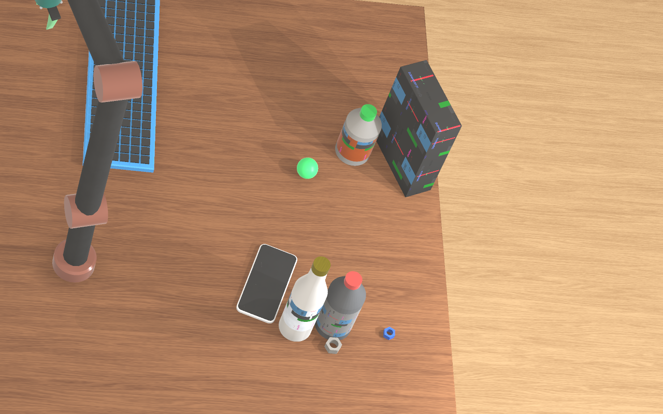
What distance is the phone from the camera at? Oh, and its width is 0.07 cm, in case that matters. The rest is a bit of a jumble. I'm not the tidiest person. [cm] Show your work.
0.07 cm can't be right, so I'll go by the picture.
True size ~ 7.2 cm
Opposite edges: (248, 276), (285, 290)
Apparent size = sqrt((285 - 248)**2 + (290 - 276)**2) = 40 px
Focal length ~ 2120 px
Depth = focal length * true size / apparent size = 2120 * 7.2 / 40 = 381.6 cm
